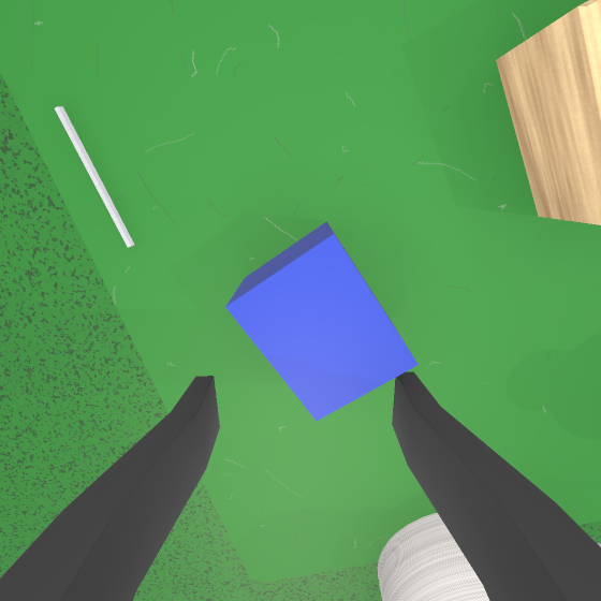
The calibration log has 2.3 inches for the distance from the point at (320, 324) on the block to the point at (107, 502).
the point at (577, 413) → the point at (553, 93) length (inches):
4.6
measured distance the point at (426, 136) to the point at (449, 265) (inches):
1.6
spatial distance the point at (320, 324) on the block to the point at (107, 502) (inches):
2.3
